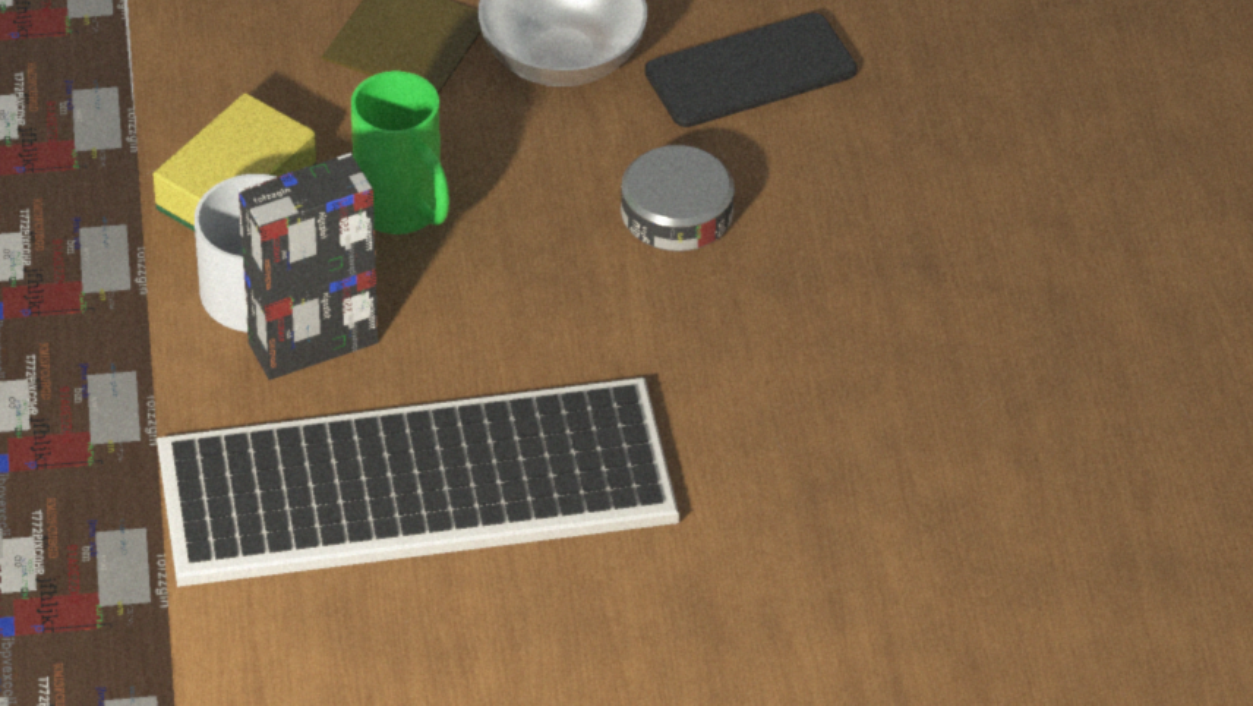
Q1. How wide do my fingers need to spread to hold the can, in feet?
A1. 0.3ft

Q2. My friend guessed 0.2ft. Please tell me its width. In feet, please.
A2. 0.3ft

